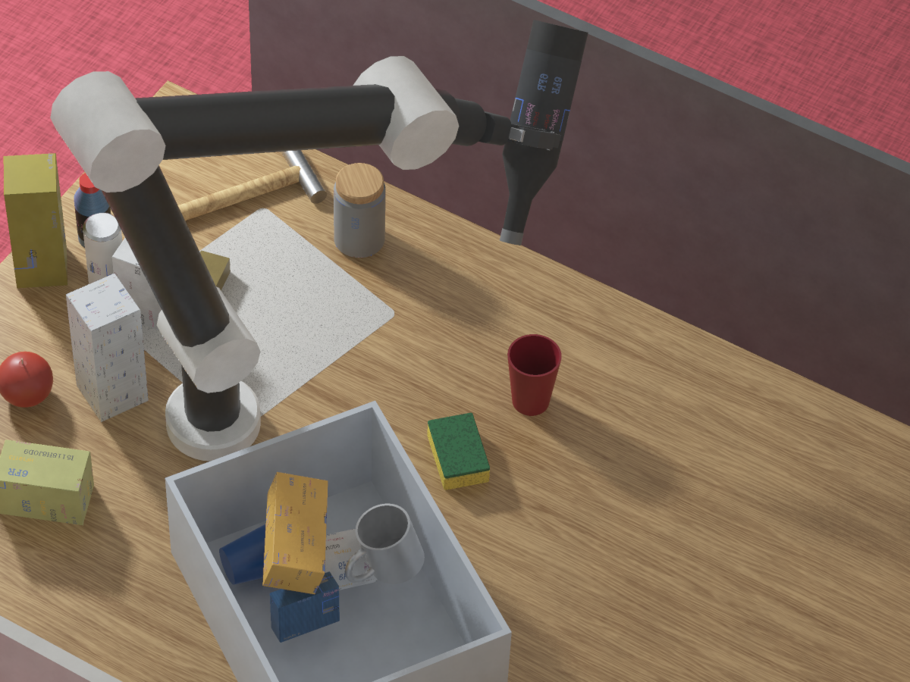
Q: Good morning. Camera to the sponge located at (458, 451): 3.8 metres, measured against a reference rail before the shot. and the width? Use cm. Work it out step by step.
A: Distance from the camera ≈ 380.0 cm, as given
Endpoints: (435, 458), (482, 443)
Size in the image = sqrt((482 - 435)^2 + (458 - 443)^2) = 49 px
Focal length ≈ 2910 px
Actual size = distance from the camera * size in the image / focal length = 380.0 * 49 / 2910 = 6.4 cm
